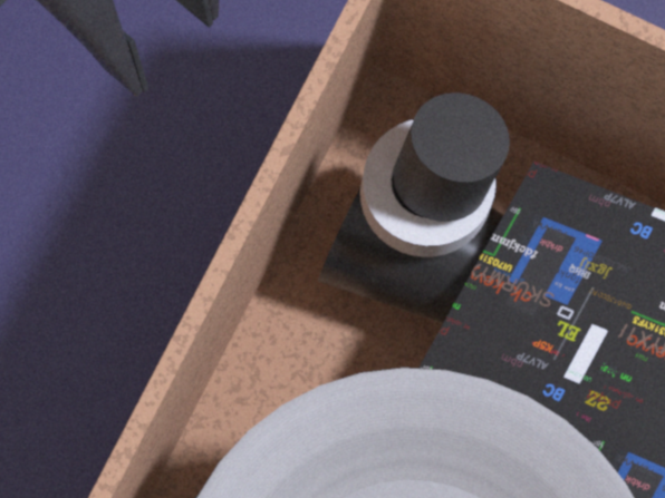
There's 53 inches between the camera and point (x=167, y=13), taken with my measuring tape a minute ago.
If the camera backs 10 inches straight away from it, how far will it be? 63 inches
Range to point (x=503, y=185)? 52.4 inches
